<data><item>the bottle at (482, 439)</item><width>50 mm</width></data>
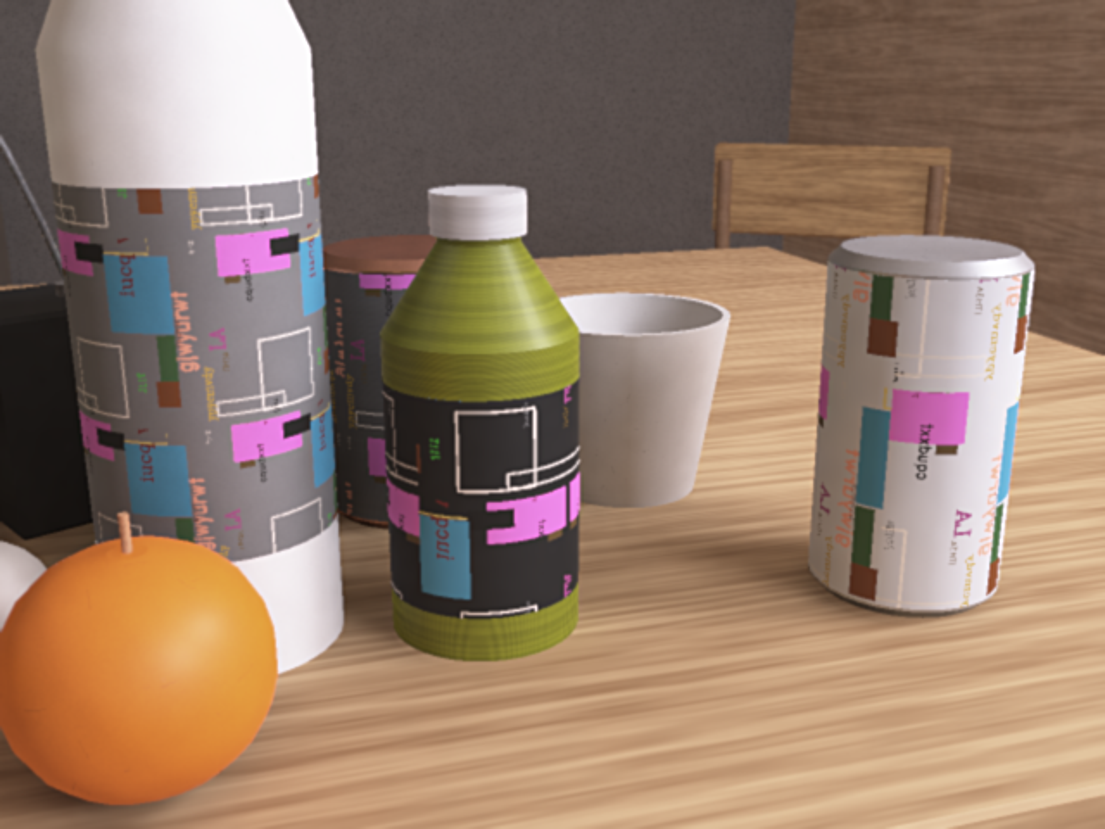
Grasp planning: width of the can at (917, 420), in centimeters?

5.2

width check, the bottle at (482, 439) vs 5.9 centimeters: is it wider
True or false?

false

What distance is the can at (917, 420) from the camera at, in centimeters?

31.3

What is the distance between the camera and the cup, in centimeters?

39.4

